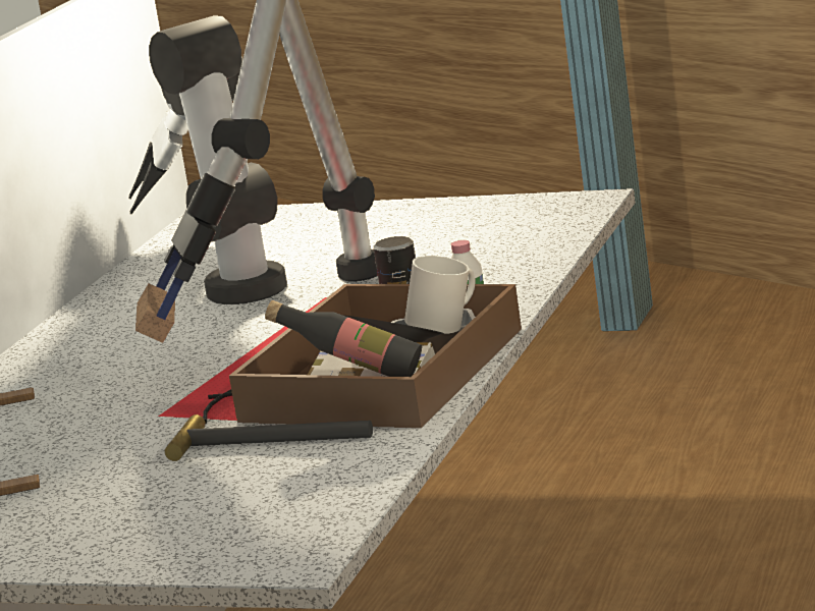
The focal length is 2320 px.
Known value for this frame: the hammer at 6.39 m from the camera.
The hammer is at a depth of 6.39 m.
